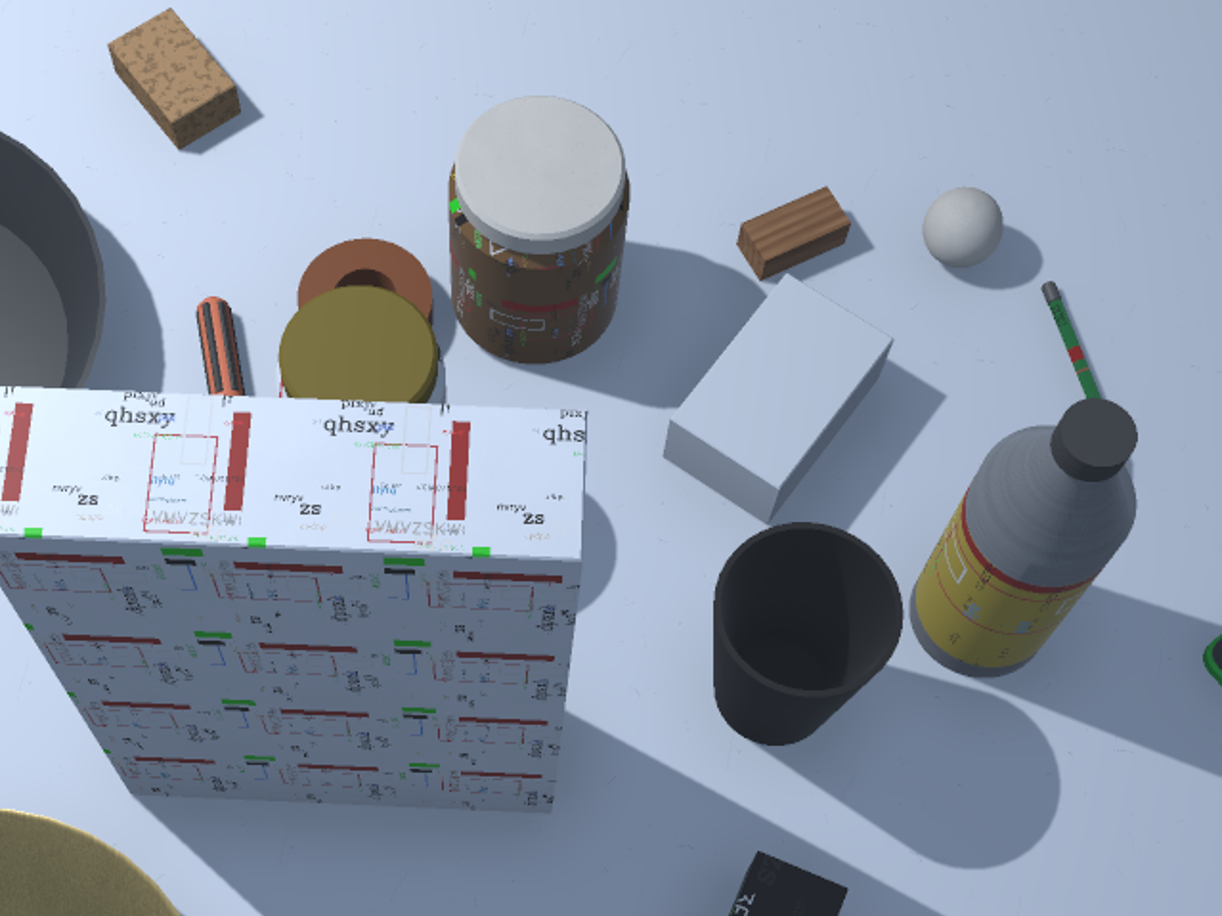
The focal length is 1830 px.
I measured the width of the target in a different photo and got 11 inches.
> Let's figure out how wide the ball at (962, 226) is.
1.5 inches.
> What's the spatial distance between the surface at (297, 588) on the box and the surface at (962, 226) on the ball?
18.6 inches.
